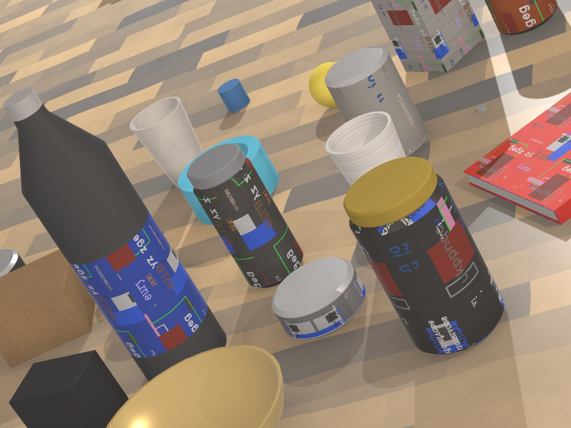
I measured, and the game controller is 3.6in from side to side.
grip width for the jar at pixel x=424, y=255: 3.3in
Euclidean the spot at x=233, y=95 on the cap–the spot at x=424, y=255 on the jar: 29.2in
